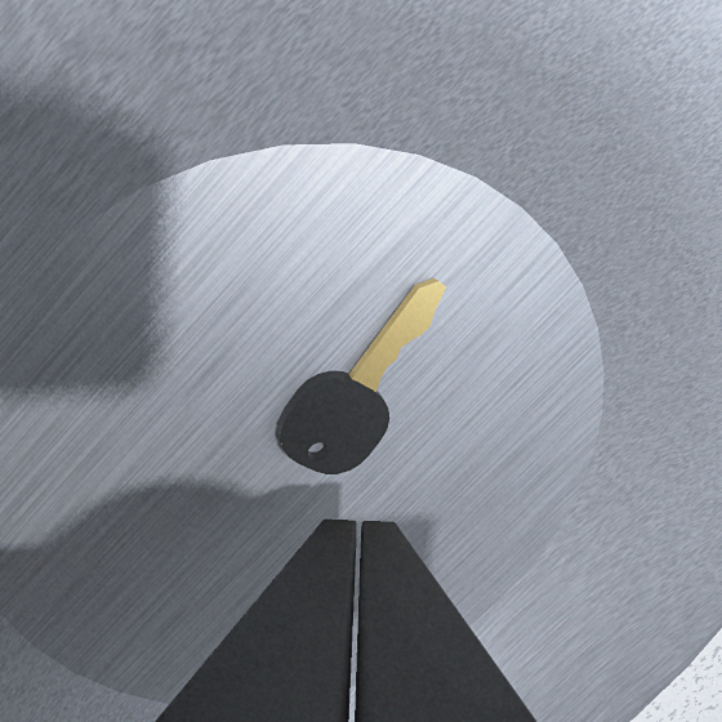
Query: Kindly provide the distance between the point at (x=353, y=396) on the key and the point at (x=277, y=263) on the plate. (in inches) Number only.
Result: 1.1
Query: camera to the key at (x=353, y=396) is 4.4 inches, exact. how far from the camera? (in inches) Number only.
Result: 4.4
